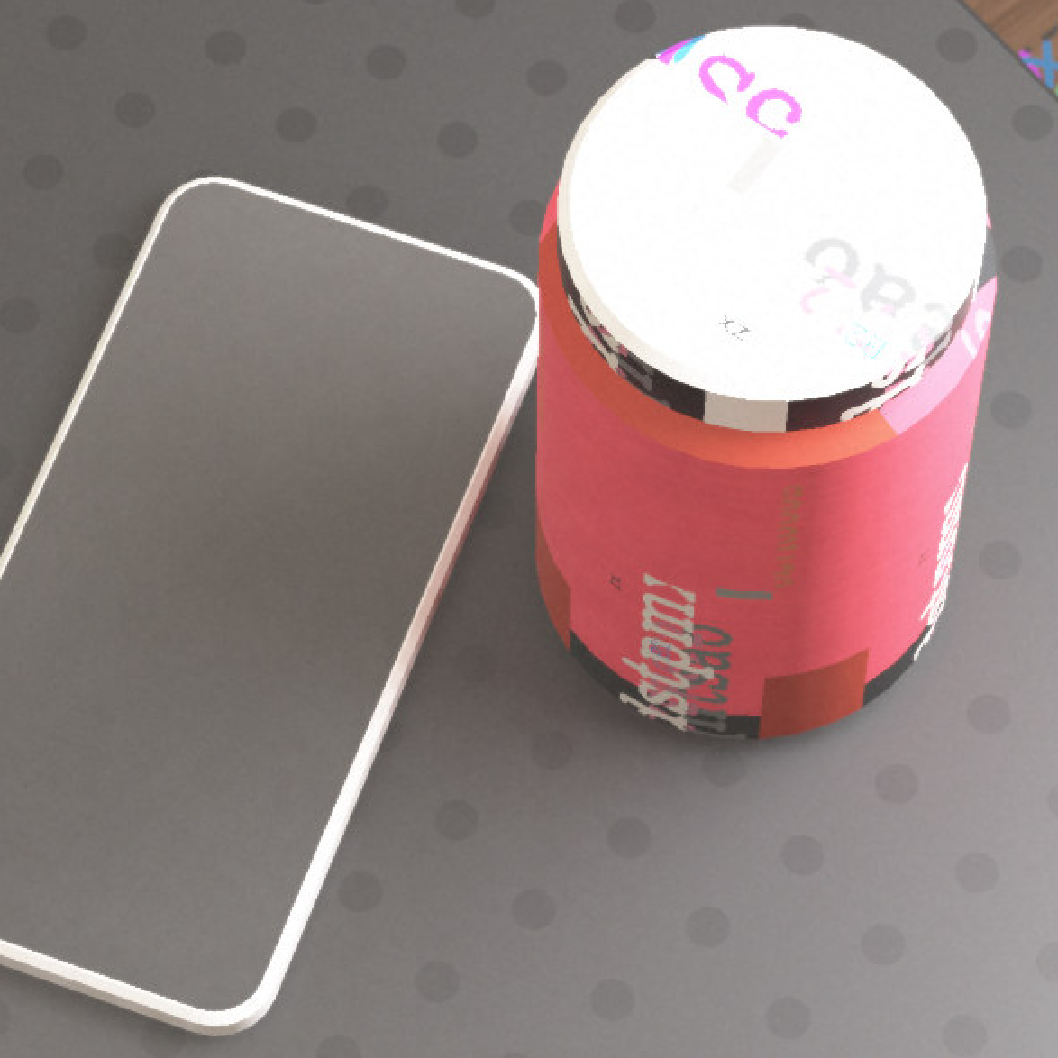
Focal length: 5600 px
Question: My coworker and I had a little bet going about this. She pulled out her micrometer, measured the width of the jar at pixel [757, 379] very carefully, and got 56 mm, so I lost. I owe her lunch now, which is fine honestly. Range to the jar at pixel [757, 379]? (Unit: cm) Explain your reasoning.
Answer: True span ≈ 5.6 cm (your figure)
Edges: (537, 380), (978, 385)
Span in the image = √((978 − 537)² + (385 − 380)²) = 441 px
Depth = focal length × true span ÷ span in the image = 5600 × 5.6 ÷ 441 = 71.1 cm
